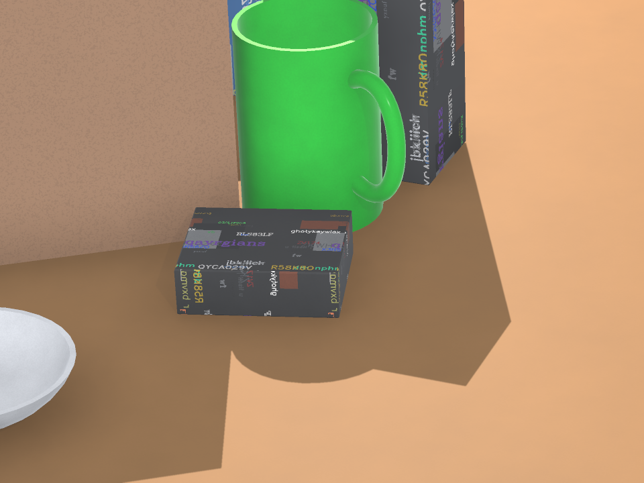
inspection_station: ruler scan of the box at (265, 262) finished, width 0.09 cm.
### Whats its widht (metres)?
About 0.09 m, going by the photo. Is 0.09 cm a typo?

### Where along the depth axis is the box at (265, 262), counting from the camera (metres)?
Approx. 1.35 m.

